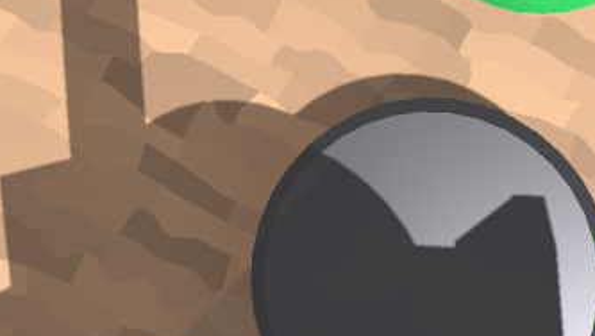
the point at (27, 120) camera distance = 0.25 m
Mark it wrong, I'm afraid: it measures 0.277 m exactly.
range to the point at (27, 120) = 0.277 m
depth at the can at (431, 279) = 0.213 m
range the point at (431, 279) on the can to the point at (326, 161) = 0.041 m
